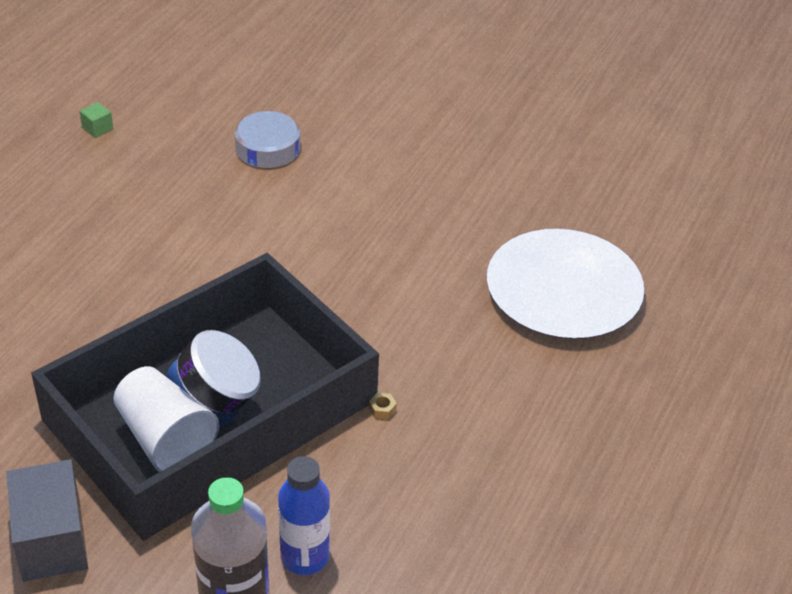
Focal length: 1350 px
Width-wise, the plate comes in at 0.18 m.
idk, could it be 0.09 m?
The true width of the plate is 0.18 m.
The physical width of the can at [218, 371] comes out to 0.08 m.
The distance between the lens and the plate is 1.62 m.
